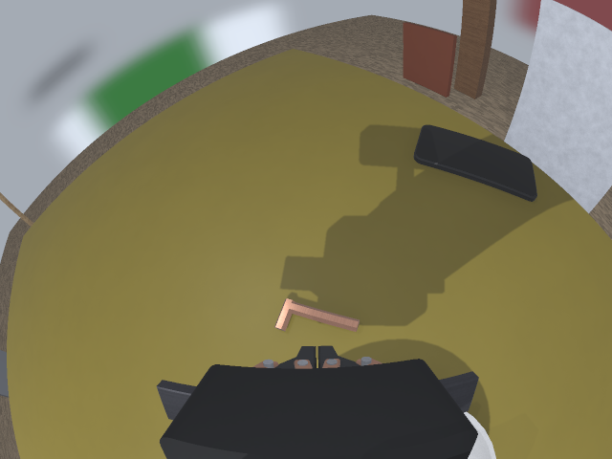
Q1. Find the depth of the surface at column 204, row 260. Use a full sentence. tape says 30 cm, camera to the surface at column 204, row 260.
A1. Measured from the camera, the surface at column 204, row 260 is 30 cm away.

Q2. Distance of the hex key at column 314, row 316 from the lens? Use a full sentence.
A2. The camera is separated from the hex key at column 314, row 316 by 23 cm.

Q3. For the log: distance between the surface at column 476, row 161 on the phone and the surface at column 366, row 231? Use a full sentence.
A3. The segment joining the surface at column 476, row 161 on the phone and the surface at column 366, row 231 has a length of 20 cm.

